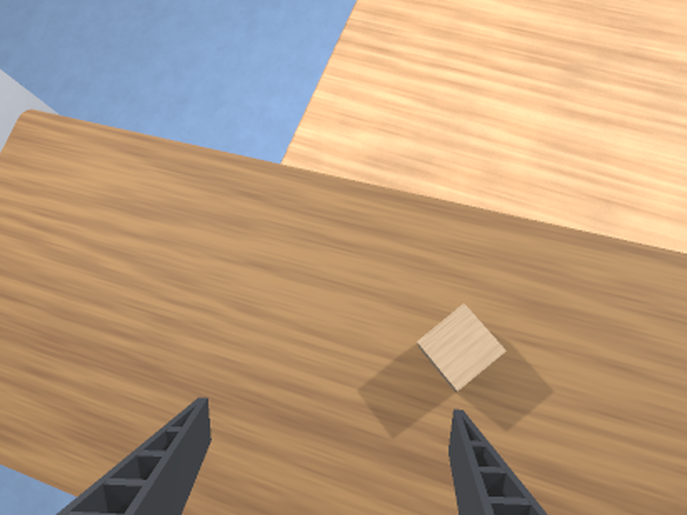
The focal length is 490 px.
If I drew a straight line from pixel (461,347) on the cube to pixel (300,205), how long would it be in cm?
14.6 cm

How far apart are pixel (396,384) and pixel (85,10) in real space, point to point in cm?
It's about 192.1 cm.

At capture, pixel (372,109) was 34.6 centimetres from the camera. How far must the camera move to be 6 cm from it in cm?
That would be 28.6 cm.

